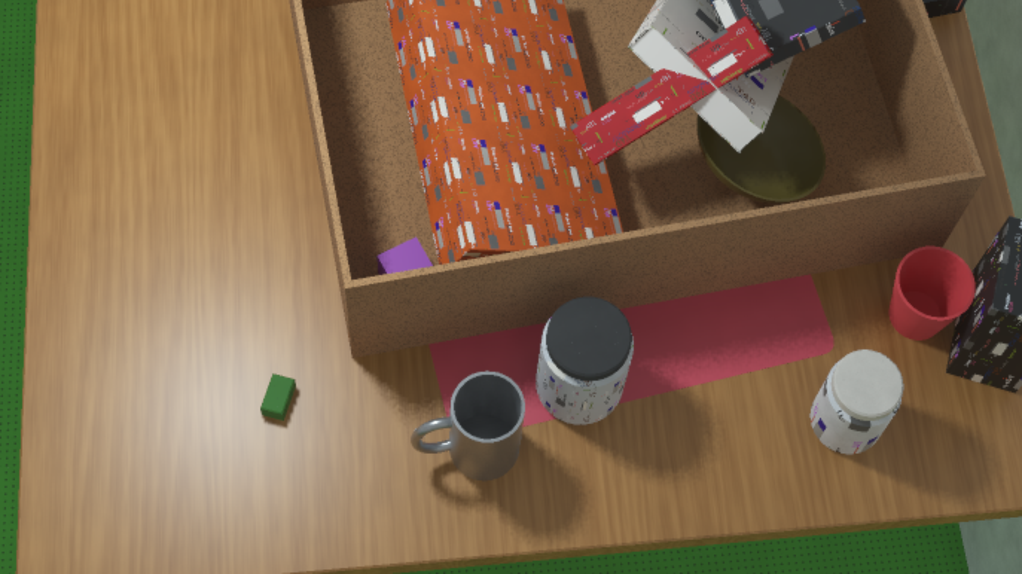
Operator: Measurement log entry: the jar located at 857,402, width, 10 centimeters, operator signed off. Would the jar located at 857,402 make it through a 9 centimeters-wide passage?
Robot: no
